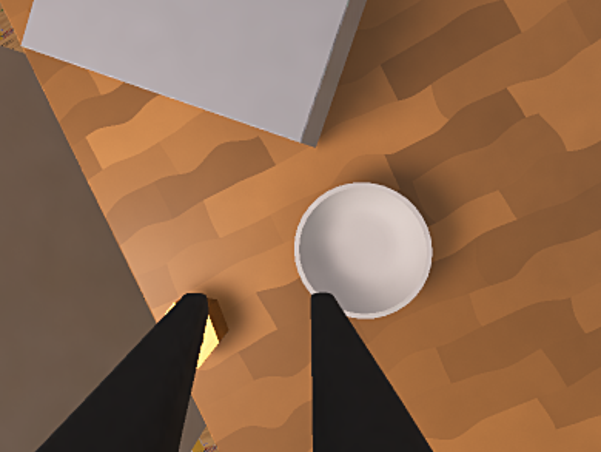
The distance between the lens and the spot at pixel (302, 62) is 20.2cm.
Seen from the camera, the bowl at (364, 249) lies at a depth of 27.4cm.
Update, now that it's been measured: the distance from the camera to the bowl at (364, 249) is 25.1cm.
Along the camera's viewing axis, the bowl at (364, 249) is 25.1cm out.
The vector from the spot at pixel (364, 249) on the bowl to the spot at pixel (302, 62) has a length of 11.5cm.
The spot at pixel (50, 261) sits 64.3cm from the camera.
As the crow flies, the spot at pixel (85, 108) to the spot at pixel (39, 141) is 55.6cm.
